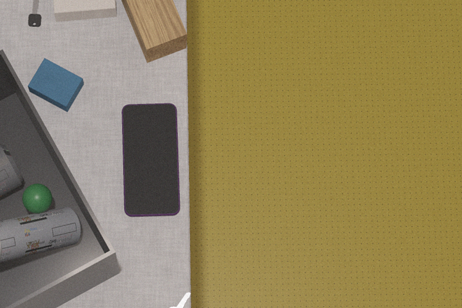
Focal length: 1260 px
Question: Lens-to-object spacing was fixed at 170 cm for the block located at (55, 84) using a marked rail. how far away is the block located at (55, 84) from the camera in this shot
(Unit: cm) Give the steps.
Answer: Depth = 170.0 cm, as given
No estimate is needed, so the answer is 170.0 cm.
